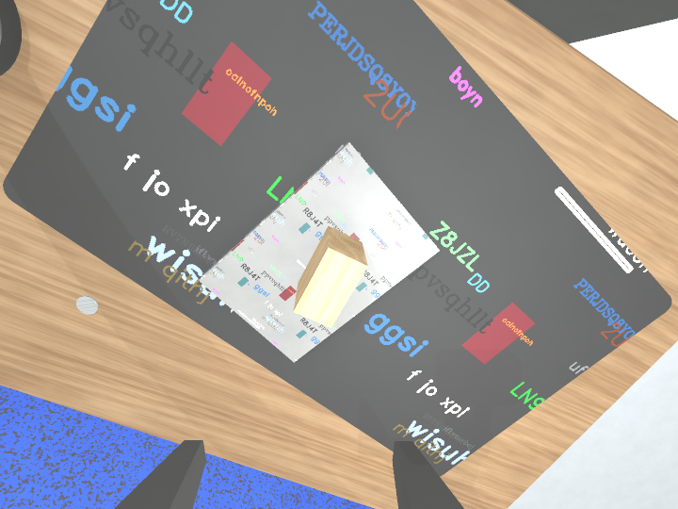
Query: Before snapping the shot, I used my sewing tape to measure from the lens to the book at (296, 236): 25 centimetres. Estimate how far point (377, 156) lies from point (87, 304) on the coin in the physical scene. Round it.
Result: 23 centimetres
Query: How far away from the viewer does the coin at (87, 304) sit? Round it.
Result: 27 centimetres
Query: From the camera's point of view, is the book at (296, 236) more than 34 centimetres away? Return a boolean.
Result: false
